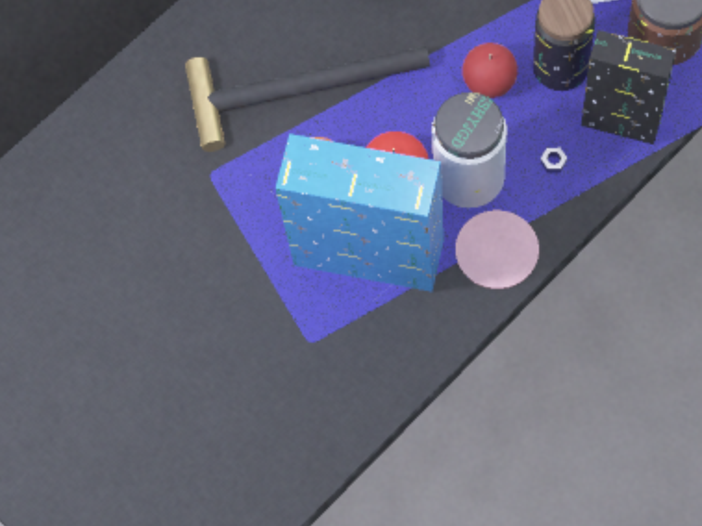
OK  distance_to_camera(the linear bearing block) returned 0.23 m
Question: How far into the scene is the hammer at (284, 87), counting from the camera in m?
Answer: The camera is separated from the hammer at (284, 87) by 2.2 m.

